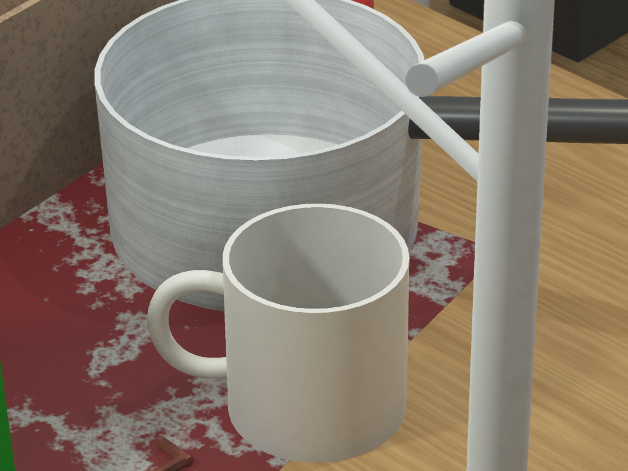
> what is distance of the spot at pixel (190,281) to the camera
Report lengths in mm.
Estimated at 1086 mm.
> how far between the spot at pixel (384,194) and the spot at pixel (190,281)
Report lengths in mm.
Approximately 138 mm.
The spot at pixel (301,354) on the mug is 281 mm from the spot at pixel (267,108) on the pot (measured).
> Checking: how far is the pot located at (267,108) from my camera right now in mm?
The depth is 1310 mm.
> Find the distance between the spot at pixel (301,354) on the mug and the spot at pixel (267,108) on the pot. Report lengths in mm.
Straight line: 281 mm.
